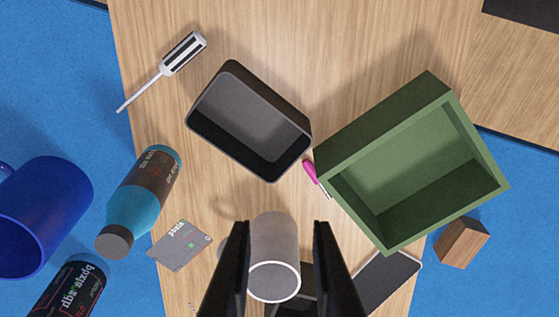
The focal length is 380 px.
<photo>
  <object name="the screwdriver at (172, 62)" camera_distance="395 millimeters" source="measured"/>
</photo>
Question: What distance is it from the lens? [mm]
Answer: 395

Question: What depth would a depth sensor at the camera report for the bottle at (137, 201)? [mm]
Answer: 363

